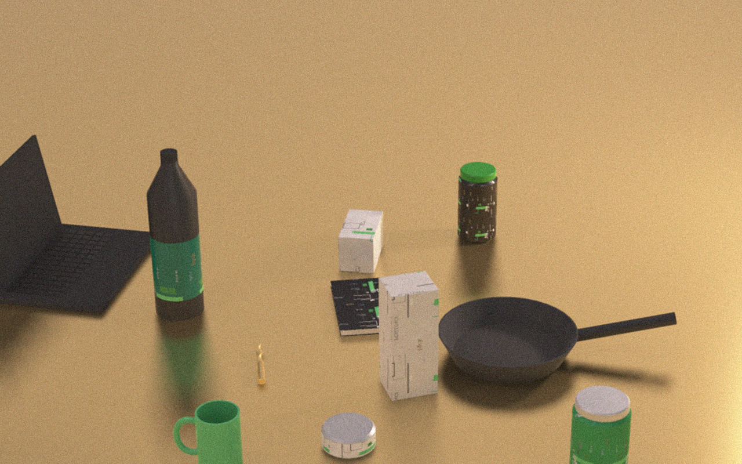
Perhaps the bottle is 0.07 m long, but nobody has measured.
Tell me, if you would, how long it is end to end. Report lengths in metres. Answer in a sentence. Along its longest axis, the bottle measures 0.32 m.
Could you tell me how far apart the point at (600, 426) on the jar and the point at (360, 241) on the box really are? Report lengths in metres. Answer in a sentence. The Euclidean distance from the point at (600, 426) on the jar to the point at (360, 241) on the box measures 0.8 m.
